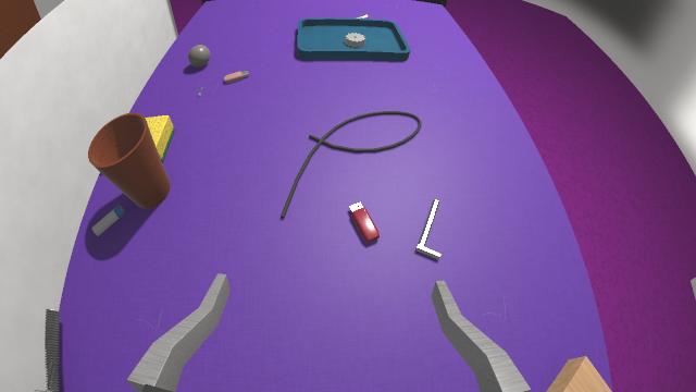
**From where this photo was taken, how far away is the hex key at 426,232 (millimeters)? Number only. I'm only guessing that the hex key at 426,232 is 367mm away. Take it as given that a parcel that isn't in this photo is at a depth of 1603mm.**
331

